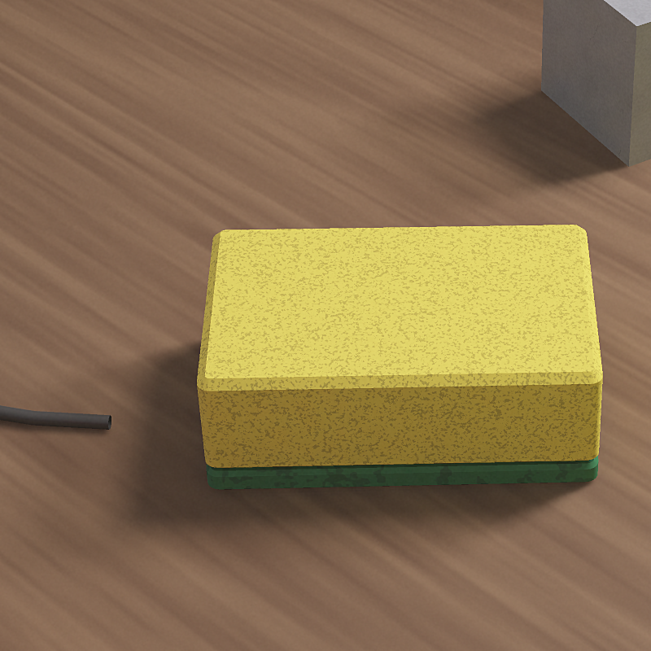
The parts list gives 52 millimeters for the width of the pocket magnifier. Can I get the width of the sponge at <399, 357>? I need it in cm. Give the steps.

Distance from the camera ≈ 48.5 cm
Edge pixels: (200, 360), (600, 352)
Size in the image = √((600 - 200)² + (360 - 352)²) = 400 px
Focal length ≈ 2110 px
Real size = distance from the camera × size in the image / focal length = 48.5 × 400 / 2110 = 9.2 cm
